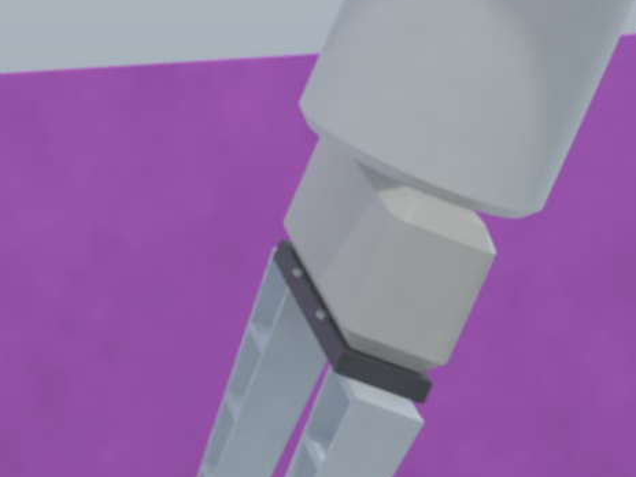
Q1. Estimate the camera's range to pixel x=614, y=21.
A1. Close to 80 cm.

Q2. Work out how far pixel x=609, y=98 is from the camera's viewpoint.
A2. Estimated at 151.5 cm.

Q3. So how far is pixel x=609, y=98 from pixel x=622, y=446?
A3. Roughly 15.5 cm in a straight line.

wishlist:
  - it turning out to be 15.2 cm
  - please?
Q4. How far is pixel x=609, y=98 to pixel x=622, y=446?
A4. Close to 15.5 cm.

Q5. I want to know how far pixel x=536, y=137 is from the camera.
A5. That's 79.8 cm.

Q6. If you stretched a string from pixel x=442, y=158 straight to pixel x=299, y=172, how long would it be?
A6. 68.8 cm

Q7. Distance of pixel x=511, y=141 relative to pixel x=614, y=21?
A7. ~3.7 cm

